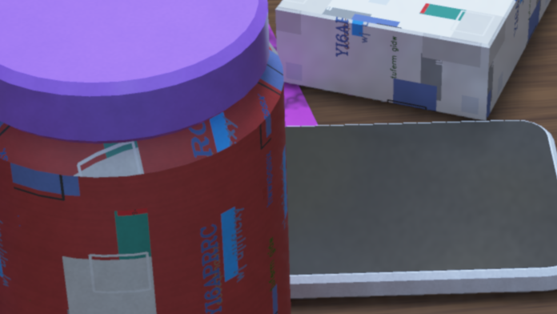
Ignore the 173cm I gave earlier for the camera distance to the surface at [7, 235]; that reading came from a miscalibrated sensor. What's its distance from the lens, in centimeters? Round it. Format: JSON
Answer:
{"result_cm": 40}
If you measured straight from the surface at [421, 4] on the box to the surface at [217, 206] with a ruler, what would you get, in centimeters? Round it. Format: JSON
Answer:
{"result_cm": 20}
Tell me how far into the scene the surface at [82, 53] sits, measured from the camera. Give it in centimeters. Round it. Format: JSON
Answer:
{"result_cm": 38}
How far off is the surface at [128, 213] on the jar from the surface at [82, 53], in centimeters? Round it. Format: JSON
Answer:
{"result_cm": 3}
